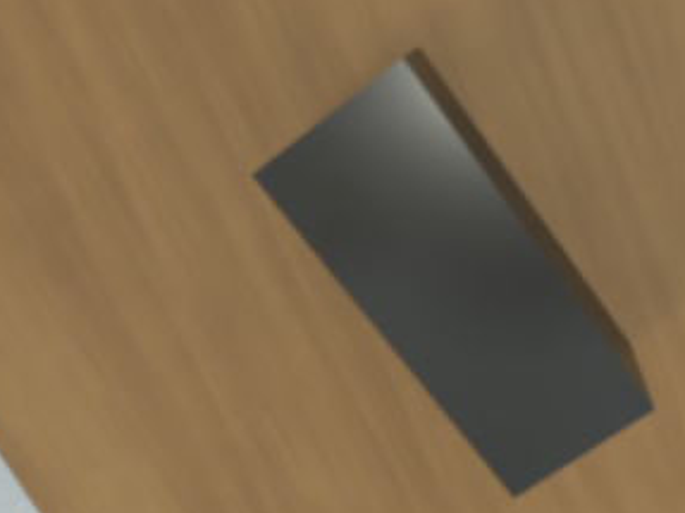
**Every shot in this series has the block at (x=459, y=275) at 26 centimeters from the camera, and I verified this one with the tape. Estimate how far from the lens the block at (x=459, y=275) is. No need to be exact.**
26 centimeters

